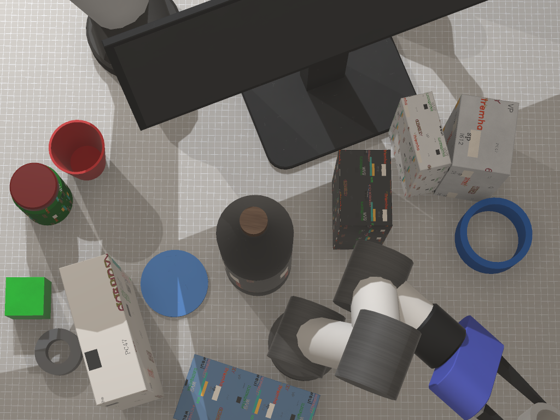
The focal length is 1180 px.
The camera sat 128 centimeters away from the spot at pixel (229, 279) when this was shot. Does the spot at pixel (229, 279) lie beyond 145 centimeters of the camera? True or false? false
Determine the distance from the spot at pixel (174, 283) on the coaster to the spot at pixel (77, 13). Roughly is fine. 33 centimeters
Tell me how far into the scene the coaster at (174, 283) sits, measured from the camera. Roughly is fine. 130 centimeters
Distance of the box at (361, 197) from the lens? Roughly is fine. 117 centimeters
